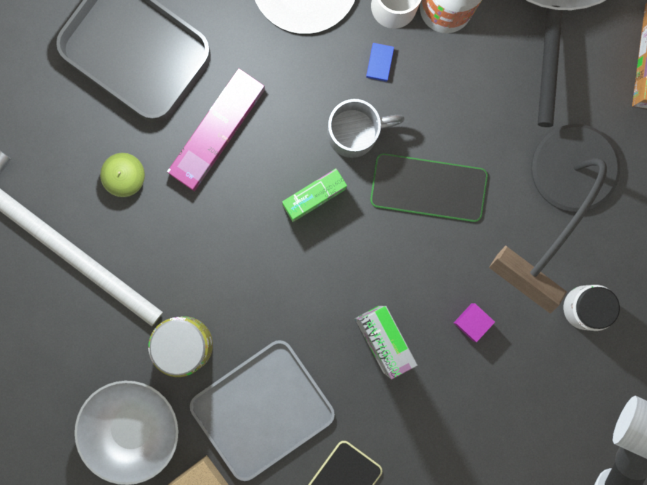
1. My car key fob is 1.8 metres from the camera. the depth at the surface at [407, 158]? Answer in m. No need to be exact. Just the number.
2
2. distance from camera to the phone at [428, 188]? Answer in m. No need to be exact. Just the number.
2
